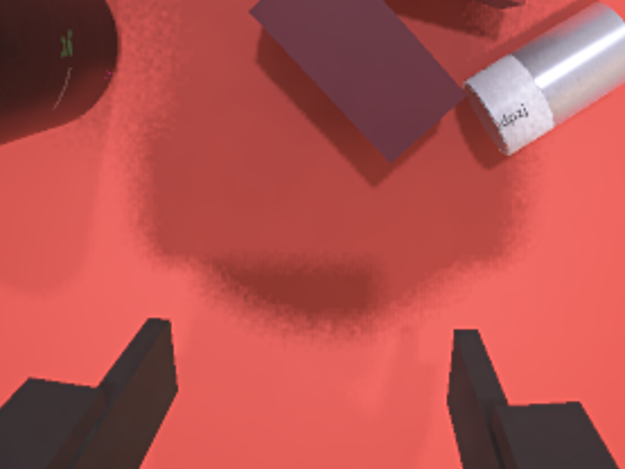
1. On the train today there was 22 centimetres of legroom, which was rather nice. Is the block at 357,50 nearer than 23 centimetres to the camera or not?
yes
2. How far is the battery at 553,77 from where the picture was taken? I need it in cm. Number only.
15
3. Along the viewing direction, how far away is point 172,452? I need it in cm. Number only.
23
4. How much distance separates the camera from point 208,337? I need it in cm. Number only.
21
